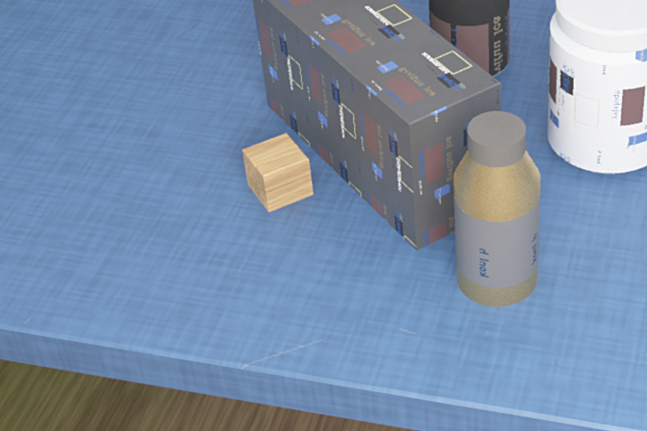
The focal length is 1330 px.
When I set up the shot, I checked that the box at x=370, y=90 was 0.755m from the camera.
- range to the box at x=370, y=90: 0.755m
